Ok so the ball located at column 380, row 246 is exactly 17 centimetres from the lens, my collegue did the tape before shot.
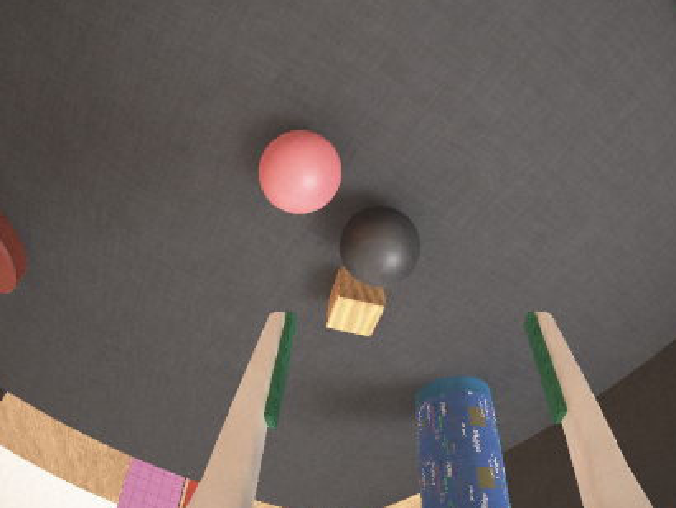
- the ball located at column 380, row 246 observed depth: 17 centimetres
